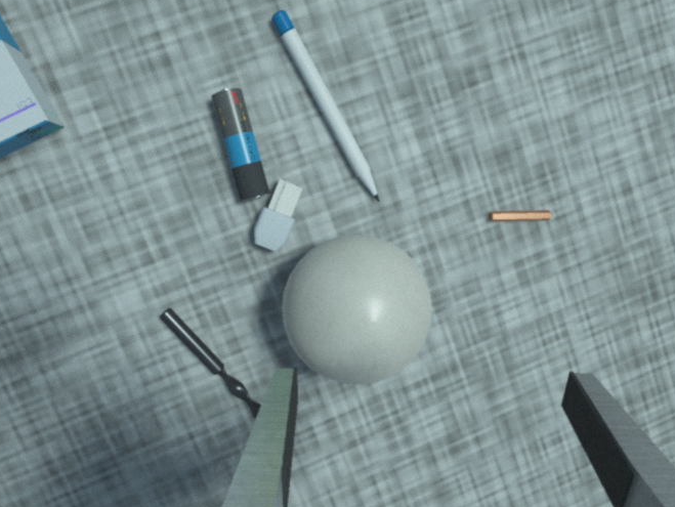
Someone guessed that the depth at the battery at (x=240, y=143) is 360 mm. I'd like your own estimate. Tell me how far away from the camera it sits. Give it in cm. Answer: 25.3
